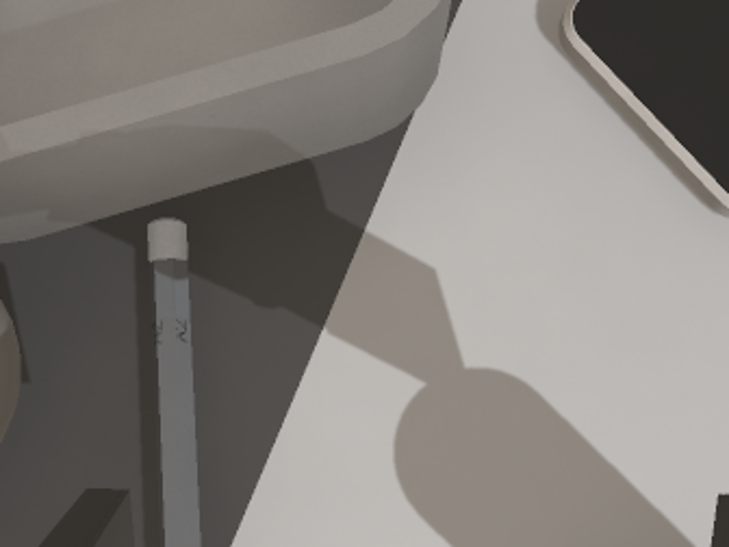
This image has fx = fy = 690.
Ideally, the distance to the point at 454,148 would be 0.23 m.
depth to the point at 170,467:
0.17 m
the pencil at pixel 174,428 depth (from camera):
0.17 m
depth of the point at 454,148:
0.19 m
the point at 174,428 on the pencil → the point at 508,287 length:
0.09 m
